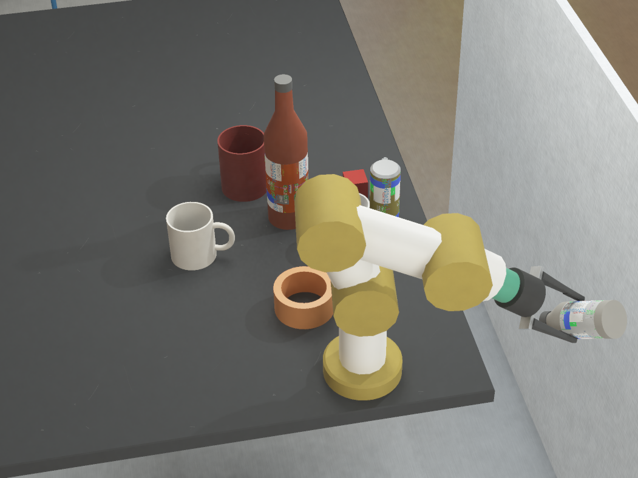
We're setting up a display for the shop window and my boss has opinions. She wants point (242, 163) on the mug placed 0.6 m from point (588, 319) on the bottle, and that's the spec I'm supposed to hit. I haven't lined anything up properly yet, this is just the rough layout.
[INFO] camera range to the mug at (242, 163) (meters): 2.2
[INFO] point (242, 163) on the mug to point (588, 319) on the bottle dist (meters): 0.7
